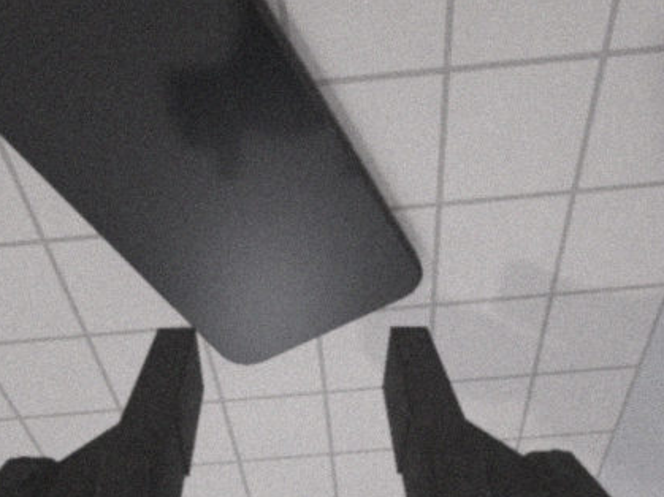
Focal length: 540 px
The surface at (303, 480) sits 10 inches from the camera.
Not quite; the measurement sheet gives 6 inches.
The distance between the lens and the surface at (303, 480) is 6 inches.
